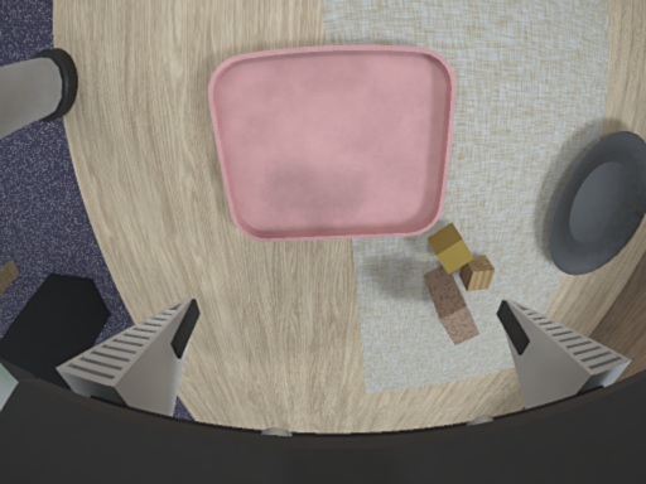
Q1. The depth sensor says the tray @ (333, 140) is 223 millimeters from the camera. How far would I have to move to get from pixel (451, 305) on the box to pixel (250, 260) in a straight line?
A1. 192 millimeters.

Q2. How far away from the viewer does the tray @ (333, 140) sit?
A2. 223 millimeters.

